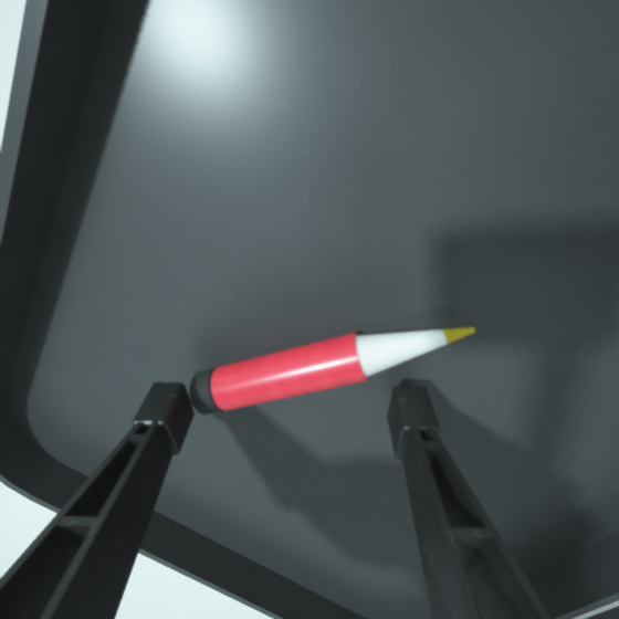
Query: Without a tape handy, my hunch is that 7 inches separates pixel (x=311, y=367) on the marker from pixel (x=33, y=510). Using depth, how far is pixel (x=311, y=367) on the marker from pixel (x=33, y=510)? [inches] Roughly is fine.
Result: It's about 8 inches.
